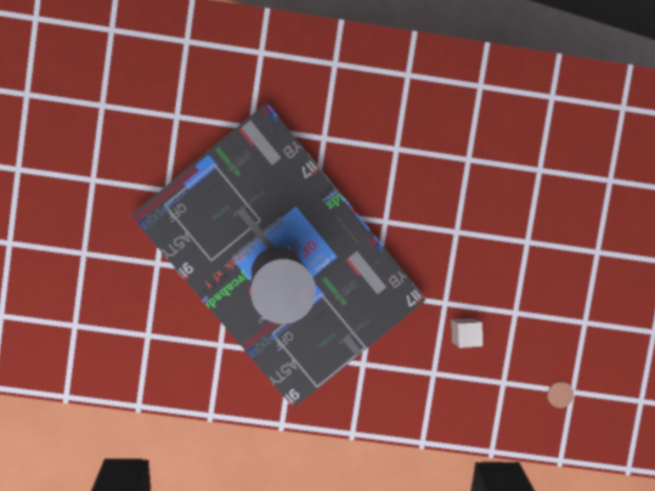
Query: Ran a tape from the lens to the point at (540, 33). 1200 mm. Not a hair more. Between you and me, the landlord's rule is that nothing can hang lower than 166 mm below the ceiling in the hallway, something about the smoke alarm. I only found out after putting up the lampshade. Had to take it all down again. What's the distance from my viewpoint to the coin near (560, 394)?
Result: Around 498 mm
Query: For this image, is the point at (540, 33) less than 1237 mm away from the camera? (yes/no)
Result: Yes
